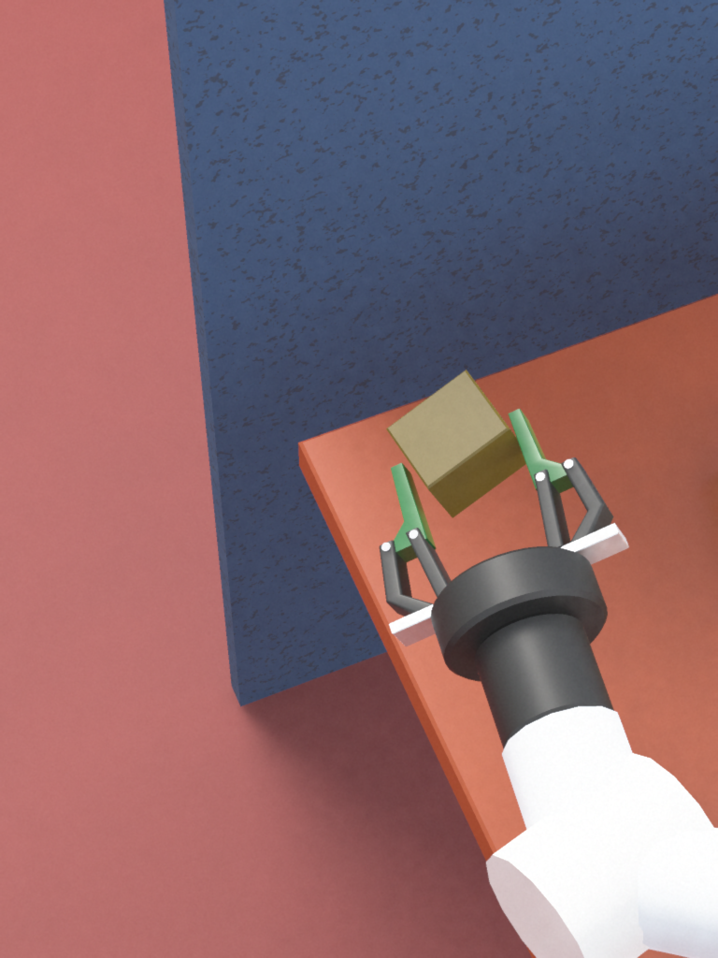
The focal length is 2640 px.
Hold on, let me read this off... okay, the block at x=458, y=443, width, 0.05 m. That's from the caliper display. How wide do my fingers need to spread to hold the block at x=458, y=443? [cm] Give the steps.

Real size ≈ 5.0 cm (from the question)
No estimate is needed, so the answer is 5.0 cm.
